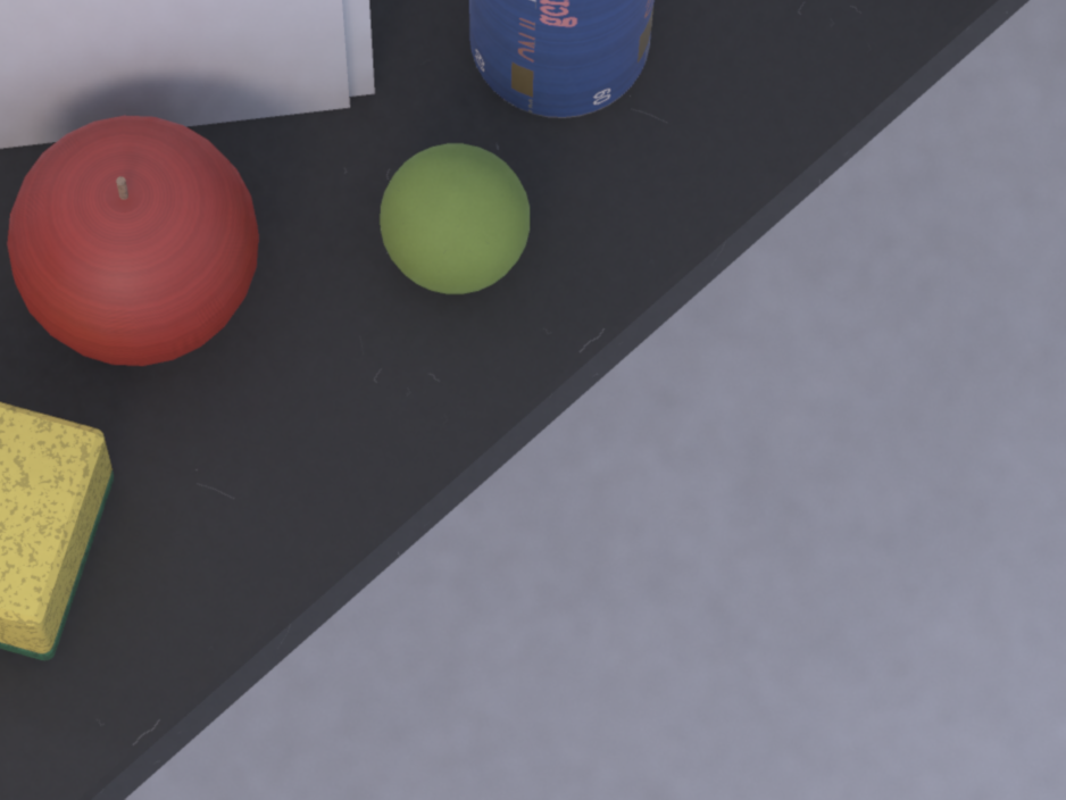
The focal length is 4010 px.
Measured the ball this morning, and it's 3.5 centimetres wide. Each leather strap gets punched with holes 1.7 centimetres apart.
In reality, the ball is 3.5 centimetres wide.
